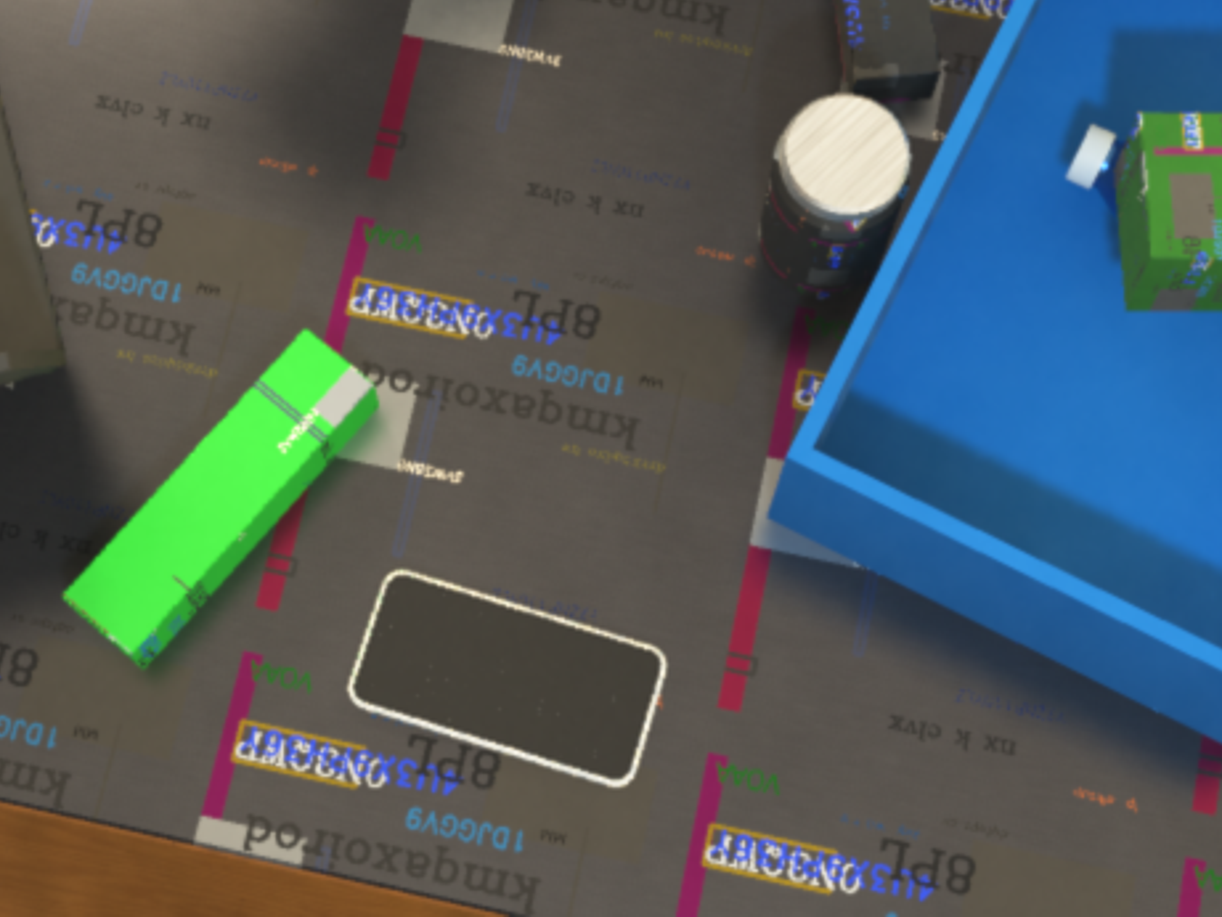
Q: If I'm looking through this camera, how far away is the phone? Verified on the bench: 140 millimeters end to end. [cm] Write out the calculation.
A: Actual size = 14.0 cm (given)
Opposite edges: (365, 633), (649, 721)
Size in pixels = sqrt((649 - 365)^2 + (721 - 633)^2) = 297 px
Focal length: about 2550 px
Distance from the camera = focal length * actual size / size in pixels = 2550 * 14.0 / 297 = 120.2 cm
